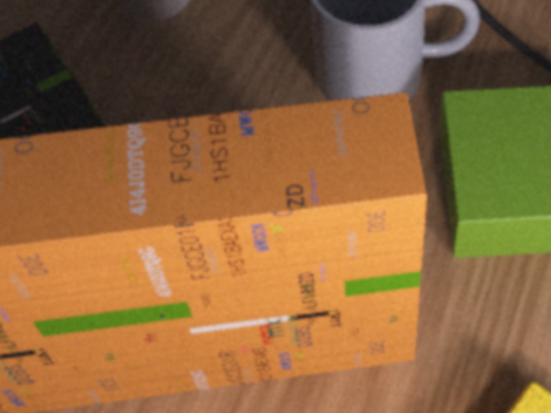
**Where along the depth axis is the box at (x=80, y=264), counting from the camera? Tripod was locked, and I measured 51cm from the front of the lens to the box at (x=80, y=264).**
51cm

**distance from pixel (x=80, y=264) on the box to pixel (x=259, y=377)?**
approx. 18.5cm

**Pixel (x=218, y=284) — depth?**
approx. 54.3cm

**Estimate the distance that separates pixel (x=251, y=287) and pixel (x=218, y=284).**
approx. 1.8cm

